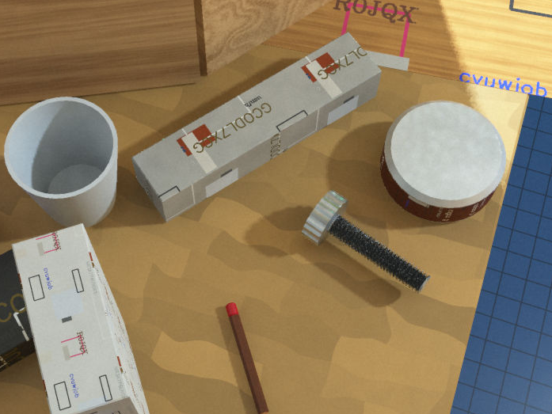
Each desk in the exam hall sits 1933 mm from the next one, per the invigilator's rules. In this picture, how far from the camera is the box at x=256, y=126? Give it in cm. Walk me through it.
Real size ≈ 5.2 cm
Endpoints: (241, 94), (277, 155)
Apparent size = √((277 - 241)² + (155 - 94)²) = 71 px
Focal length ≈ 950 px
Distance from the camera = focal length · real size / apparent size = 950 · 5.2 / 71 = 69.6 cm
